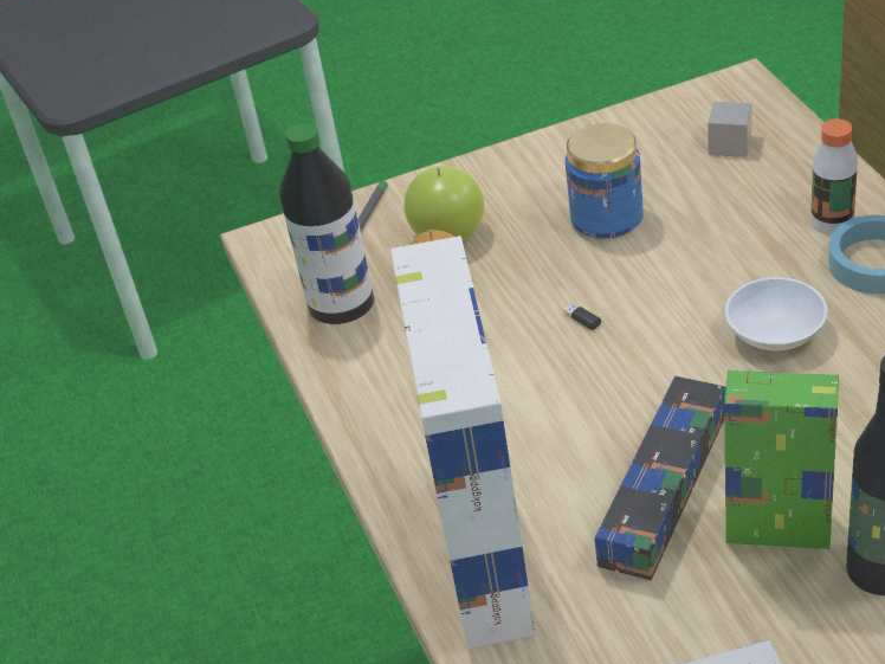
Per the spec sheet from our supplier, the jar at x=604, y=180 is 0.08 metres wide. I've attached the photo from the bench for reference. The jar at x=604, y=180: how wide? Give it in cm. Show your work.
Actual size ≈ 8.0 cm (as stated)
There's nothing to calculate: the width is 8.0 cm.
